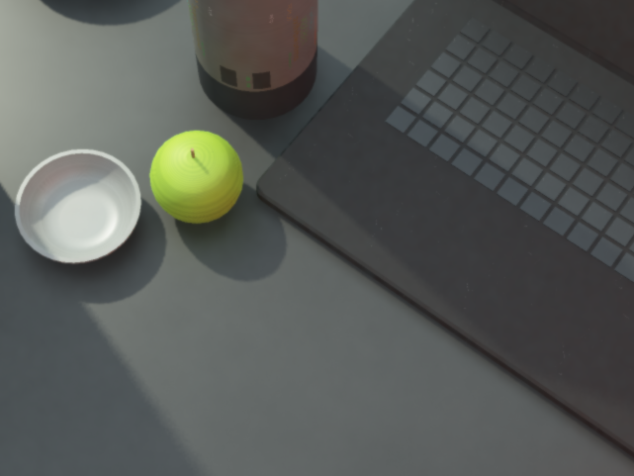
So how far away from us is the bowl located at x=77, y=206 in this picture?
876 millimetres.

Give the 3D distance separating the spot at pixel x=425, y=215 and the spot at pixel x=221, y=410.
193 millimetres.

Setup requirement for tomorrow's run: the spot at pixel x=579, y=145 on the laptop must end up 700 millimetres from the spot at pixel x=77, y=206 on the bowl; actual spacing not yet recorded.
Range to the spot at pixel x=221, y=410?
821 millimetres.

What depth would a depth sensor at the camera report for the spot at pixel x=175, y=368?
832 millimetres.

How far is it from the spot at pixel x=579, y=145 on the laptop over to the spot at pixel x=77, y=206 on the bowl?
355 millimetres.

